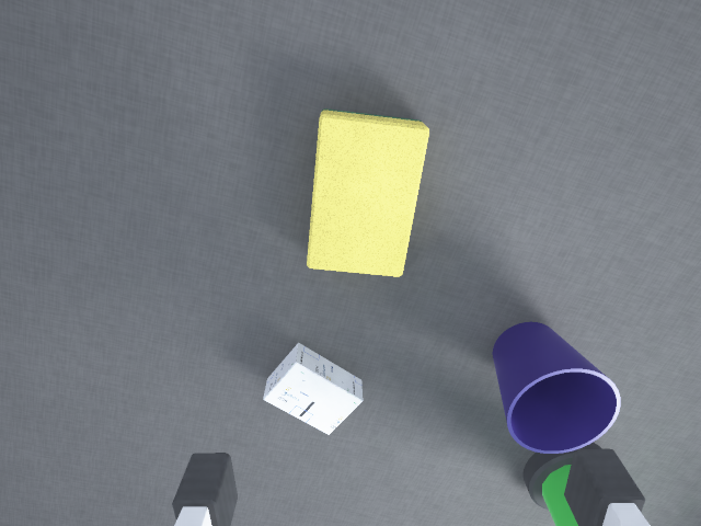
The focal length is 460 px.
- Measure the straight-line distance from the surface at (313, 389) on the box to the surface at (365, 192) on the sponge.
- roughly 7.2 inches
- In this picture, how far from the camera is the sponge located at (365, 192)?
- roughly 12.9 inches
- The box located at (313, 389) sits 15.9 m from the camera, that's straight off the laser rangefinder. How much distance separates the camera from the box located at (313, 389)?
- About 15.9 inches, going by the photo. Is 15.9 m a typo?
